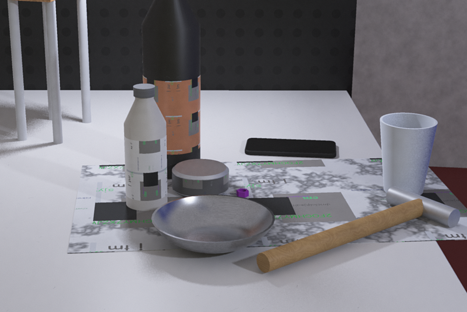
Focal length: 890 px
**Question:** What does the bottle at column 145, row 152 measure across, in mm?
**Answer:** ~58 millimetres

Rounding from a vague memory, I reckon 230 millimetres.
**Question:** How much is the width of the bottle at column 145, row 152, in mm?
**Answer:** ~58 millimetres

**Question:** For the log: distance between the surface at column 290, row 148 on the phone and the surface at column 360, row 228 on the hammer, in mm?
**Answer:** ~369 millimetres

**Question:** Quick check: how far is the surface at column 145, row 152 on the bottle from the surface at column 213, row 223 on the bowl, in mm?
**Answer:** ~136 millimetres

